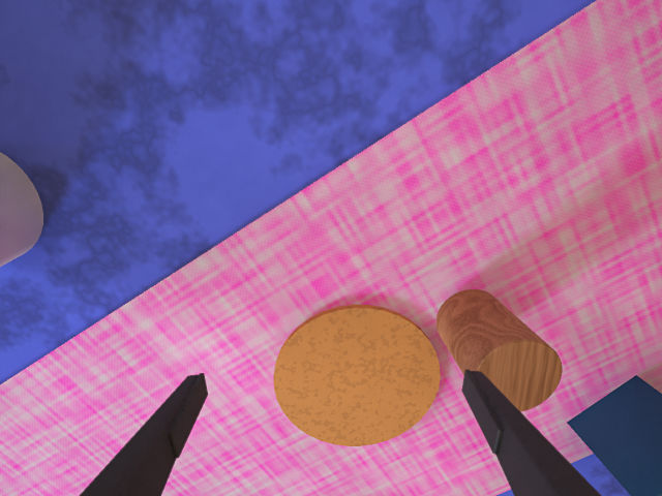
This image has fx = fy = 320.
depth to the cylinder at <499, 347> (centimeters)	13
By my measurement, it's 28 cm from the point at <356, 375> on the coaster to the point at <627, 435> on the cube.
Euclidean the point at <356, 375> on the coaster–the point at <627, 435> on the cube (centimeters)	28
